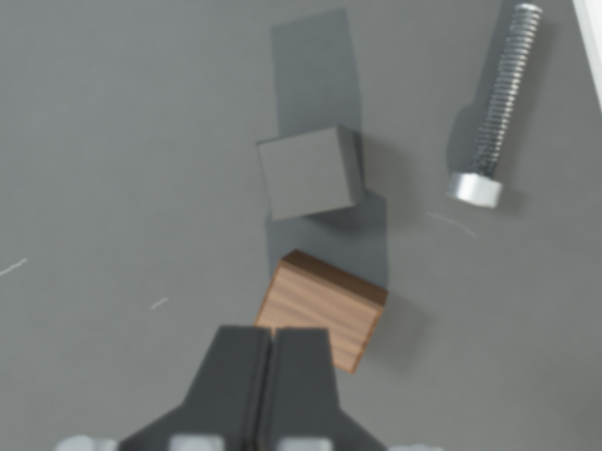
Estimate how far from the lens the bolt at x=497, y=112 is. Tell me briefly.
Estimated at 144 millimeters.
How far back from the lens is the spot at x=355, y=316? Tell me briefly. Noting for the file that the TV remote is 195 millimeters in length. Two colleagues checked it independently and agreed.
149 millimeters or so.
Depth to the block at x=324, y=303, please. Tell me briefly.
Roughly 151 millimeters.
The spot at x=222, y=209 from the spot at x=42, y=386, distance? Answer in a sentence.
My estimate is 107 millimeters.
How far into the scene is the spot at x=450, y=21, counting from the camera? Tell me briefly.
Approximately 154 millimeters.
